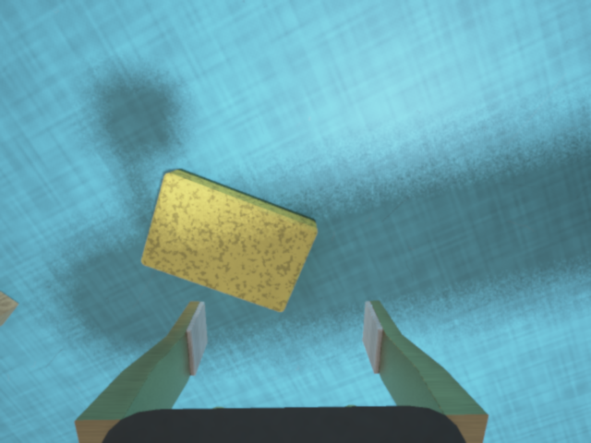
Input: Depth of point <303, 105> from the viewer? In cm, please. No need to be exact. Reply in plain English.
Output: 23 cm or so.
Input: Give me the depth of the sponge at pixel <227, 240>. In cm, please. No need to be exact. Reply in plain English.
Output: Looks like 23 cm.
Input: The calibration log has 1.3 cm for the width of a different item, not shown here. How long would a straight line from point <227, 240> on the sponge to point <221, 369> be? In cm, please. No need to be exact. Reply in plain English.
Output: ~13 cm
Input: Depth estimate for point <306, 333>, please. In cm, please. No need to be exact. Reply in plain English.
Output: About 28 cm.
